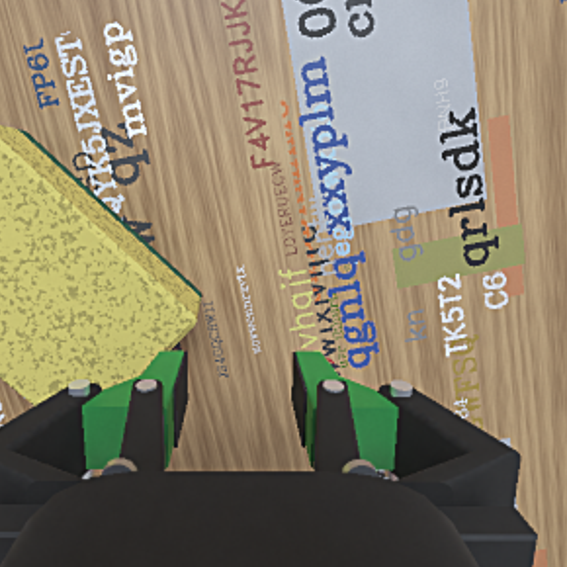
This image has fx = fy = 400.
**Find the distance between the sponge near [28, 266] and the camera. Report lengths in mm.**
approx. 122mm

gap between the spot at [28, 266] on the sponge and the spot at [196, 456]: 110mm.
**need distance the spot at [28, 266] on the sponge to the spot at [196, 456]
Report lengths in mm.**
110mm

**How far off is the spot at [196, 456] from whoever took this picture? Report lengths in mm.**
approx. 182mm

